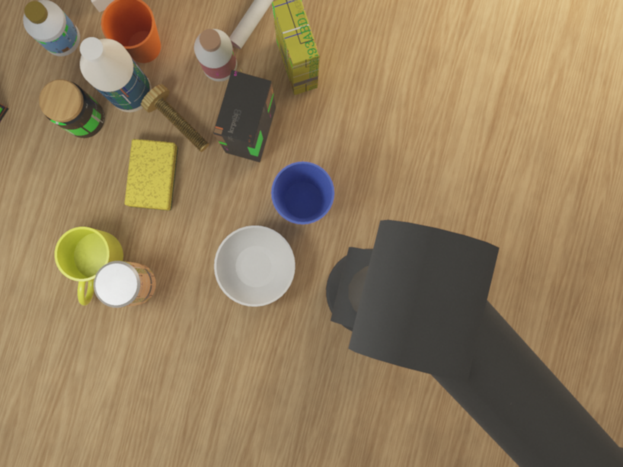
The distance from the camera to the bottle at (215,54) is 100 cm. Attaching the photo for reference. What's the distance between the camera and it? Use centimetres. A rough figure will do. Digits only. 100
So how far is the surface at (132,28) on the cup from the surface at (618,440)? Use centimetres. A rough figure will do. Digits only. 88
